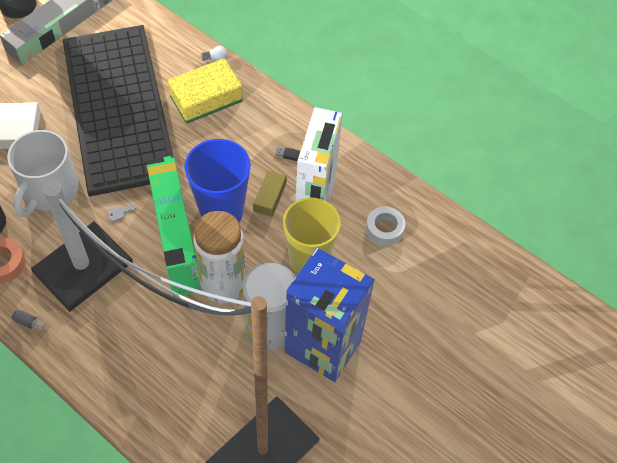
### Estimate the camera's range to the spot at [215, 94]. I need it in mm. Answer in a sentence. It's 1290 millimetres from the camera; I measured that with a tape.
That's given as 1290 millimetres.

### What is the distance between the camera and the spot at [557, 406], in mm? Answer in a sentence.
That's 1102 millimetres.

